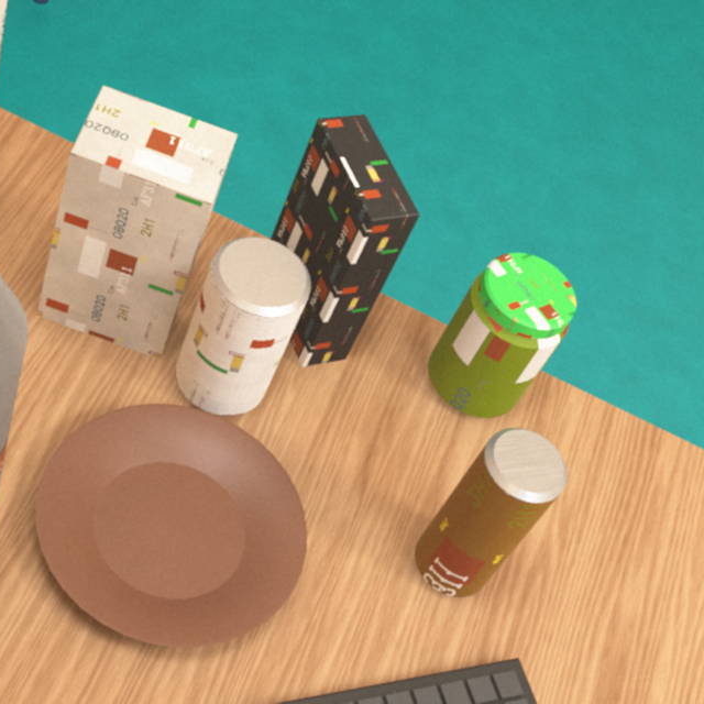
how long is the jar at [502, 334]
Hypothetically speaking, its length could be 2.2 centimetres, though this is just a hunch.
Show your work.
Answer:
Distance ≈ 98.0 cm
Endpoints: (458, 410), (547, 261)
Size in pixels = sqrt((547 - 458)^2 + (410 - 261)^2) = 174 px
Focal length ≈ 1370 px
Real size = distance * size in pixels / focal length = 98.0 * 174 / 1370 = 12.4 cm
